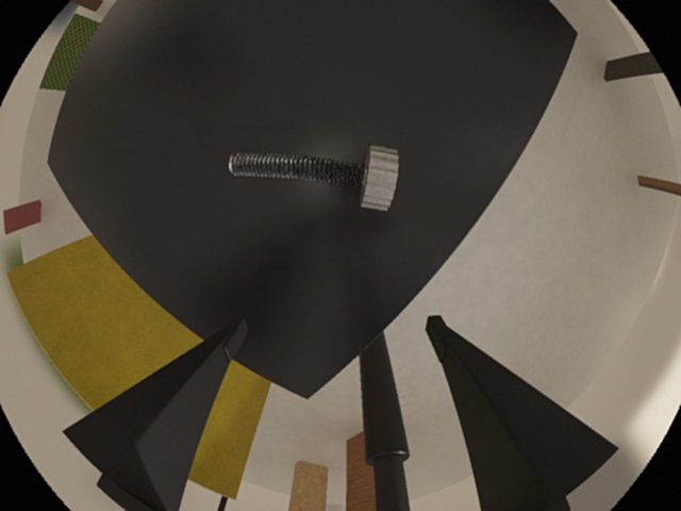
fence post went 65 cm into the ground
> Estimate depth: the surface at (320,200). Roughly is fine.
Roughly 19 cm from the viewpoint.
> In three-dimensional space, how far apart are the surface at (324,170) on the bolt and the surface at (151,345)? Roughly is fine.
Just about 55 cm.
